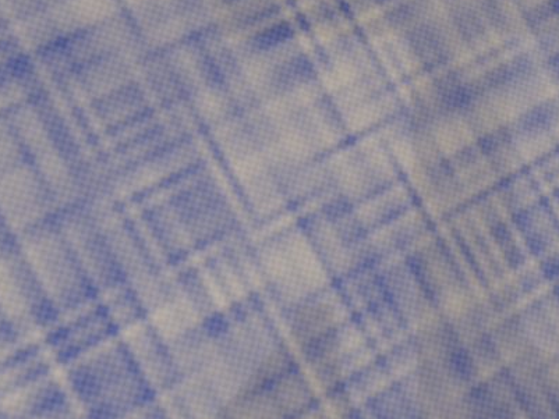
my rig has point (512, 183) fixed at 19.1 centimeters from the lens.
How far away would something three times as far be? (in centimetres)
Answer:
57.3 centimeters
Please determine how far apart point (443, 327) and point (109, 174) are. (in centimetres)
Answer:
approximately 7.9 centimeters
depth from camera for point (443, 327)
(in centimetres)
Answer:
approximately 18.2 centimeters
